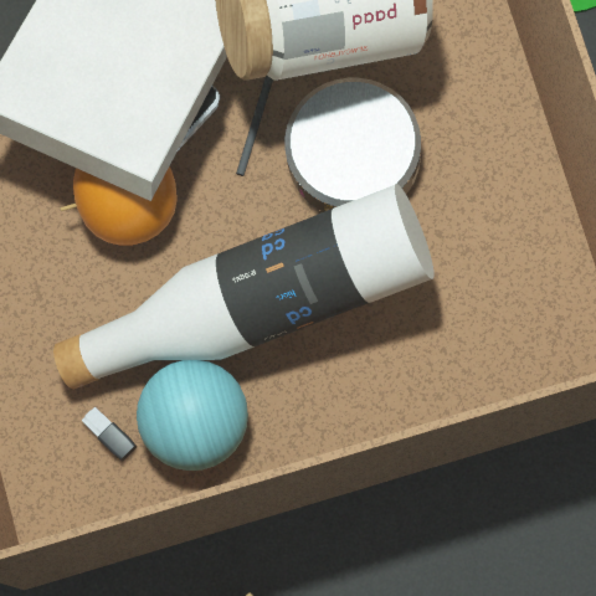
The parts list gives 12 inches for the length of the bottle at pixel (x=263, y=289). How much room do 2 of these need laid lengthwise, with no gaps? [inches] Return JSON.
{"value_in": 24}
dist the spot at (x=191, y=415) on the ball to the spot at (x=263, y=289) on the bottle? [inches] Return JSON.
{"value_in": 4.3}
